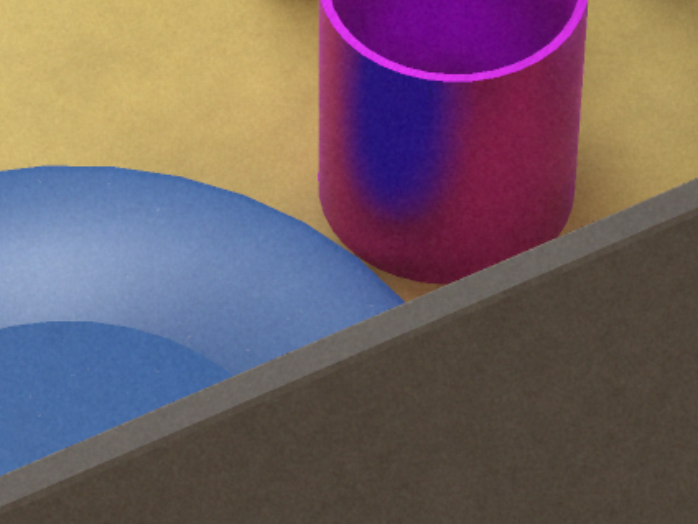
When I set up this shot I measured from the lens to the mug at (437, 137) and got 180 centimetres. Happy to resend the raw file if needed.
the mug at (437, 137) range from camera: 180 centimetres
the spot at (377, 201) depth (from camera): 184 centimetres
